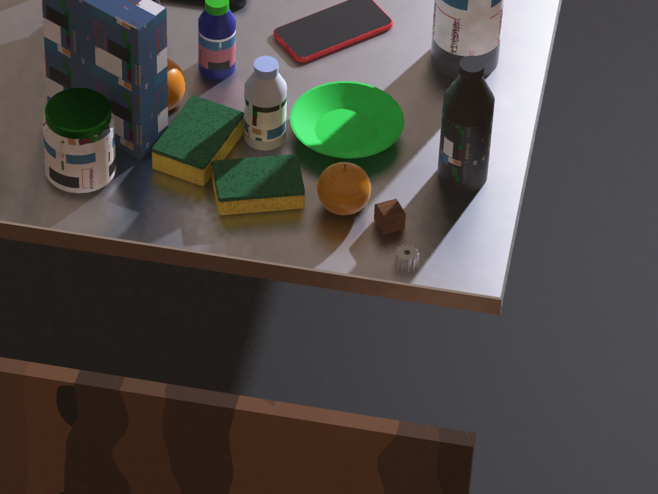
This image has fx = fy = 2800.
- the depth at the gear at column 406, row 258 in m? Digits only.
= 3.31
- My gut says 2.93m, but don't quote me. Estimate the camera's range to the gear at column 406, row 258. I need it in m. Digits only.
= 3.31
